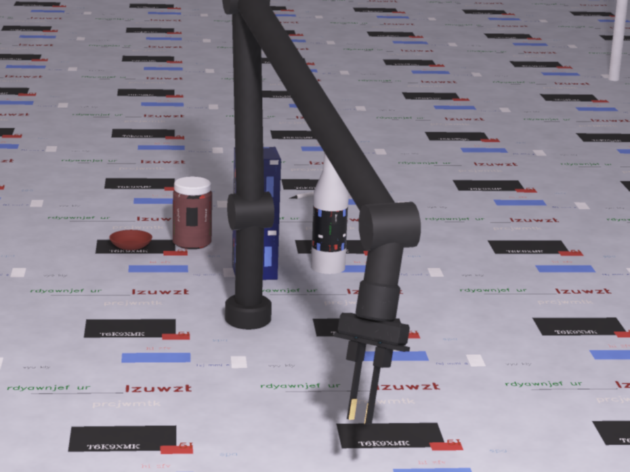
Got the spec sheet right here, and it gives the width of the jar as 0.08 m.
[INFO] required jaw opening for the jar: 0.08 m
